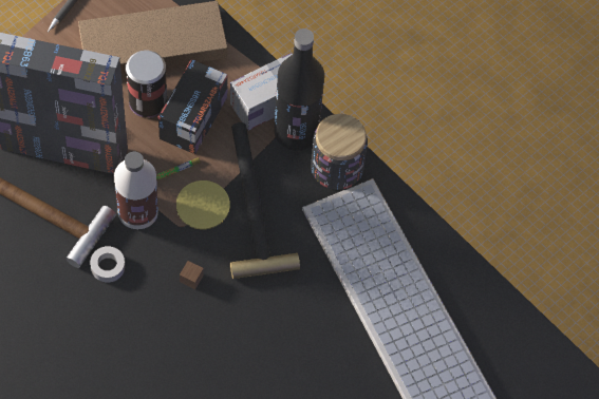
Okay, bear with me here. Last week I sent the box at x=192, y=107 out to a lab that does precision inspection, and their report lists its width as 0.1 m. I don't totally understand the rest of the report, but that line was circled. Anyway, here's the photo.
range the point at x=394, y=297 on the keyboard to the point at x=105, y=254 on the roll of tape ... 0.5 m
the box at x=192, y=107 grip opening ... 0.1 m
